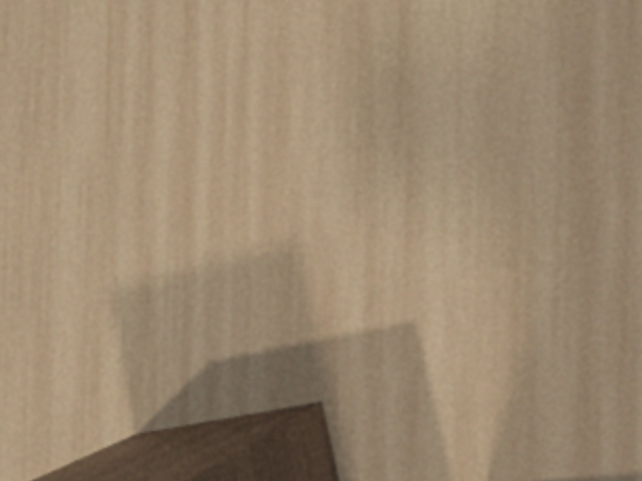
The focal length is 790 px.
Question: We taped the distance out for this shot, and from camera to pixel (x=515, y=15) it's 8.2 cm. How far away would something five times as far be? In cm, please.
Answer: 41 cm

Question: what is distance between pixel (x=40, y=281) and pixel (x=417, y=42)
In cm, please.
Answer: 6.1 cm

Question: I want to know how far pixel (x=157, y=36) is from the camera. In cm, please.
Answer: 10.2 cm

